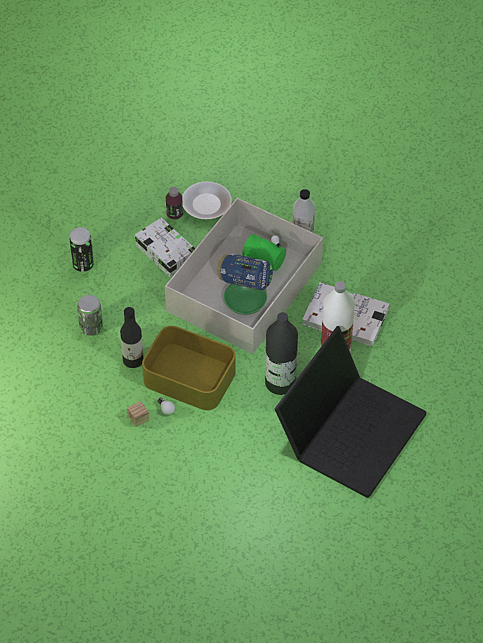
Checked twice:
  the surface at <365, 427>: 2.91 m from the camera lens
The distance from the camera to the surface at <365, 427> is 2.91 m.
